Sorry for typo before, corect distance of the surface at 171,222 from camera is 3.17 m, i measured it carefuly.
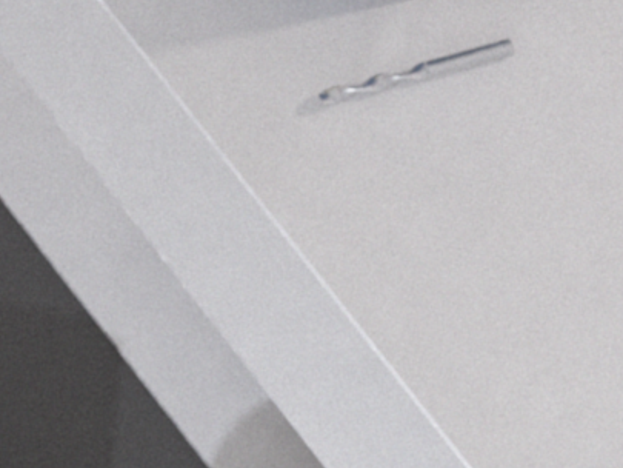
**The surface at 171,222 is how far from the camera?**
3.17 m.

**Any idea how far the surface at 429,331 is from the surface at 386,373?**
0.29 m.

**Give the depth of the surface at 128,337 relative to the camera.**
3.45 m.

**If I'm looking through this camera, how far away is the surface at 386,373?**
3.14 m.

